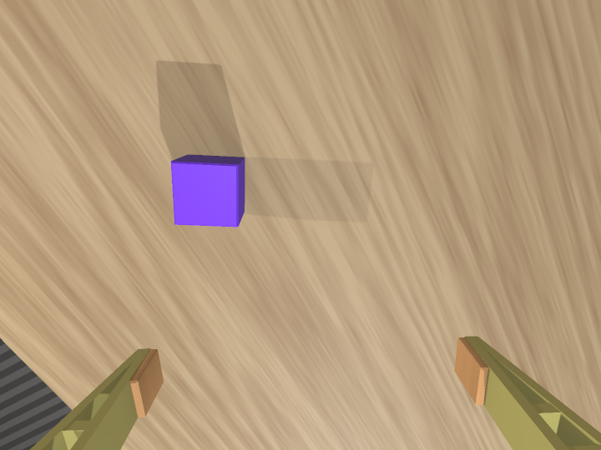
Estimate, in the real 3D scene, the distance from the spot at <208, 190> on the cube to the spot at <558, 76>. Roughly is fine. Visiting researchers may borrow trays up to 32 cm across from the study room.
25 cm
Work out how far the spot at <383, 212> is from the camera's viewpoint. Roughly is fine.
26 cm
